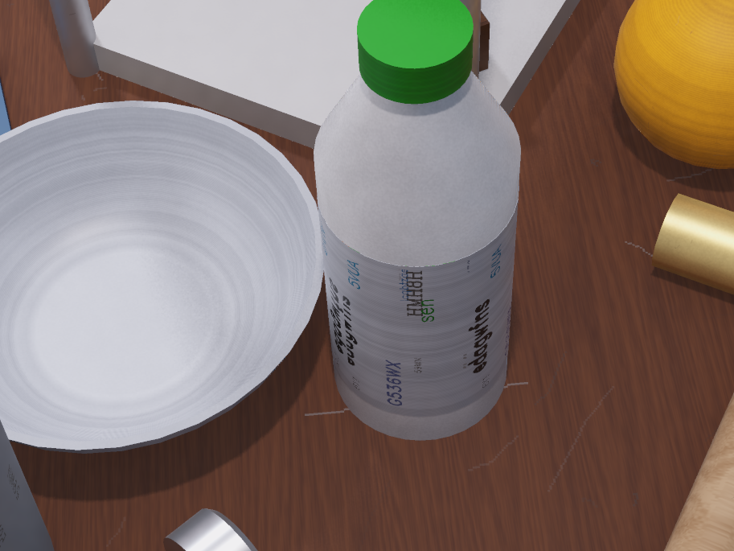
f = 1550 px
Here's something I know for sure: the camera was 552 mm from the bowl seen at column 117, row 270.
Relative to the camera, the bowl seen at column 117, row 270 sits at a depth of 552 mm.
